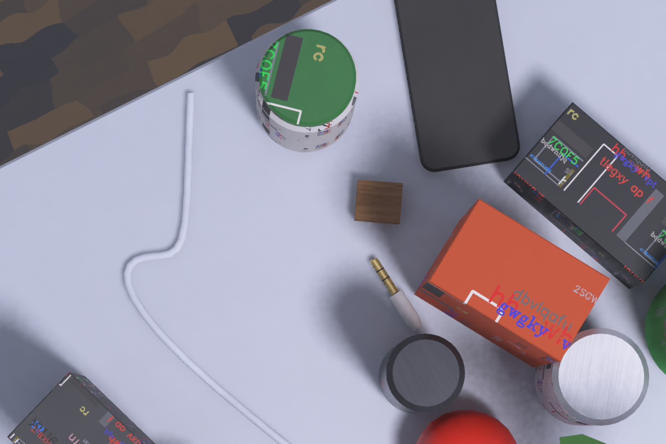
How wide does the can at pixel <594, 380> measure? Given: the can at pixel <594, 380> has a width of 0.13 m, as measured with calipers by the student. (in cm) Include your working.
Real size ≈ 13.0 cm (given)
So the width is 13.0 cm.
